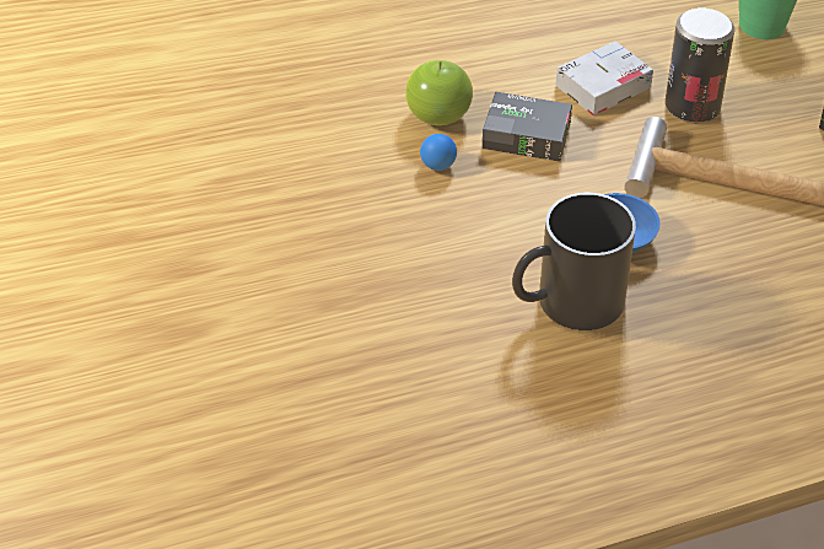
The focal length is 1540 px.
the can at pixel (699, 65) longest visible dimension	0.13 m.
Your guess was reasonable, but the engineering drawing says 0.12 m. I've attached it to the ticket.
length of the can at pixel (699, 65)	0.12 m.
